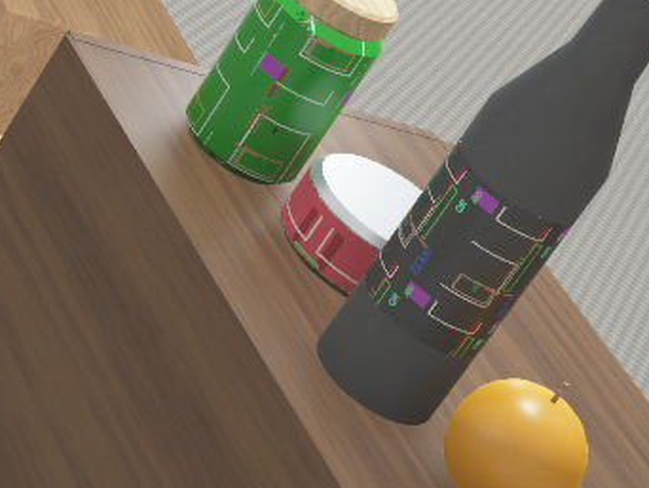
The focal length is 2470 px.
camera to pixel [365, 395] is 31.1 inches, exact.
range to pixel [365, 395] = 31.1 inches
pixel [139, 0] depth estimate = 89.7 inches
